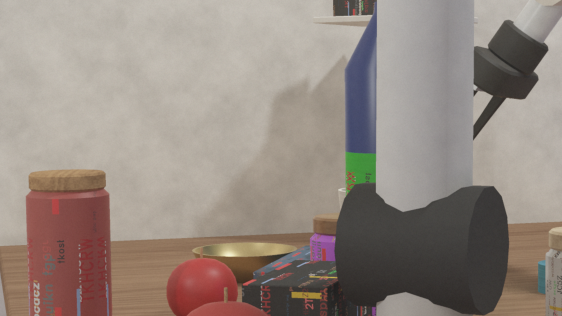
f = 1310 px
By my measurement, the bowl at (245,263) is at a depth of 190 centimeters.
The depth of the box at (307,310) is 129.8 centimeters.
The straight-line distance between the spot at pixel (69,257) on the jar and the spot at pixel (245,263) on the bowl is 44.8 centimeters.
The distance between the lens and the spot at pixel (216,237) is 248.2 centimeters.
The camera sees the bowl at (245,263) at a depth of 190 centimeters.
